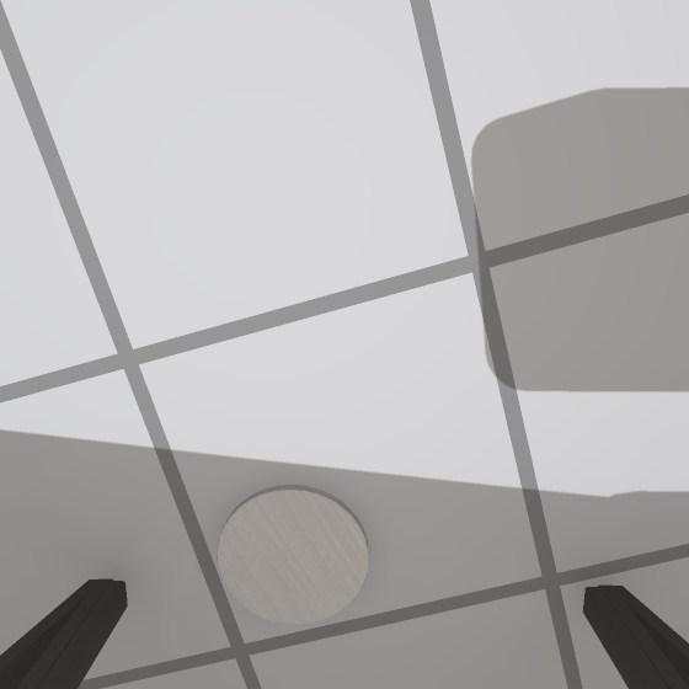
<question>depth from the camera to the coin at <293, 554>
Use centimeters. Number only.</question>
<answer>8.6</answer>
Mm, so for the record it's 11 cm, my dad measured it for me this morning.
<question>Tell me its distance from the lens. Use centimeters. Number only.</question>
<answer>11</answer>
